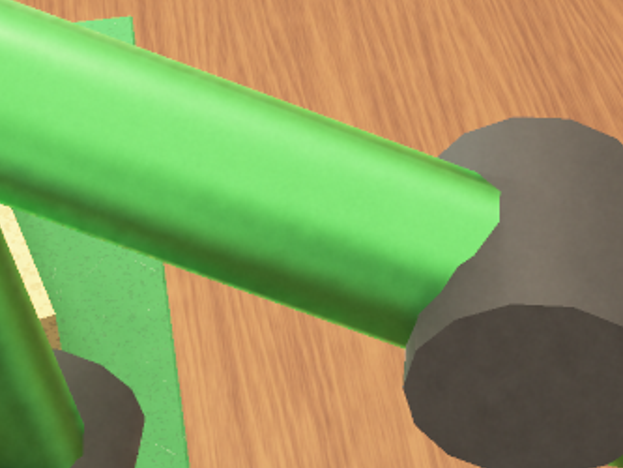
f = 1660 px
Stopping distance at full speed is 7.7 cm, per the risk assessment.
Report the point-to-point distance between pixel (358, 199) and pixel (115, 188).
8.1 cm
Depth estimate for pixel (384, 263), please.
55.4 cm
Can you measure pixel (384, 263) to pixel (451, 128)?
203.7 cm
